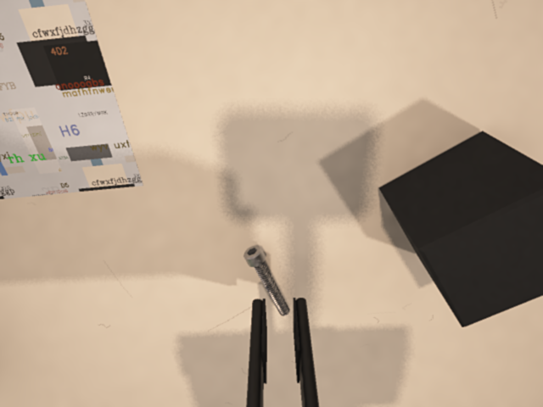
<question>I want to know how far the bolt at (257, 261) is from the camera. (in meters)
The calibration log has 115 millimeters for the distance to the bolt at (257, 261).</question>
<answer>0.115 meters</answer>
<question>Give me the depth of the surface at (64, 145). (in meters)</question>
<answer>0.1 meters</answer>
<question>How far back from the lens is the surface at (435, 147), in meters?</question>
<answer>0.103 meters</answer>
